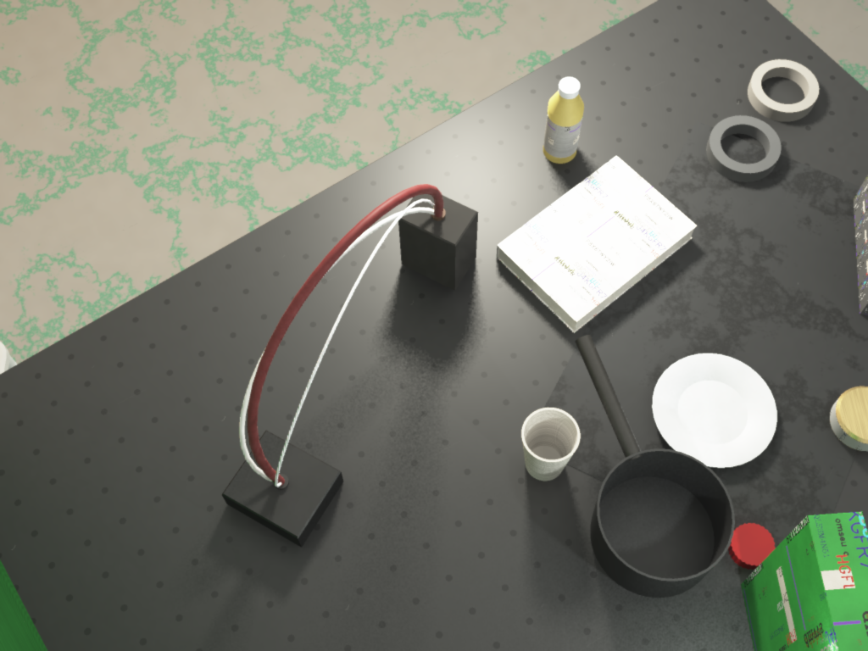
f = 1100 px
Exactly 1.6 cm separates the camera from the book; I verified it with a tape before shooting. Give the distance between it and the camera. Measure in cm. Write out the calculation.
1.6 cm can't be right, so I'll go by the picture.
True size ~ 17.4 cm
Edge pixels: (561, 197), (631, 285)
Apparent size = sqrt((631 - 561)**2 + (285 - 197)**2) = 112 px
Depth = focal length * true size / apparent size = 1100 * 17.4 / 112 = 170.9 cm
